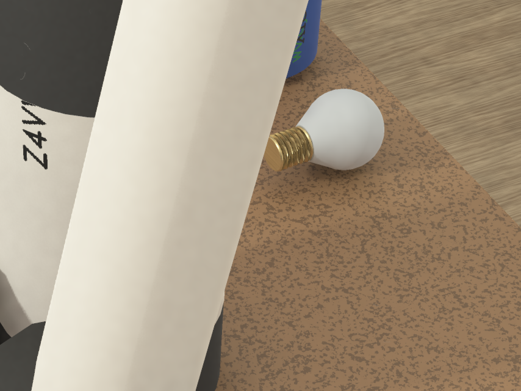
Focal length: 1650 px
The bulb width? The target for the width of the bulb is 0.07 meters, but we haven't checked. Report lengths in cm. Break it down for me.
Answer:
Distance from the camera ~ 73.8 cm
Opposite edges: (322, 94), (324, 165)
Size in the image = sqrt((324 - 322)**2 + (165 - 94)**2) = 71 px
Real size = distance from the camera * size in the image / focal length = 73.8 * 71 / 1650 = 3.2 cm
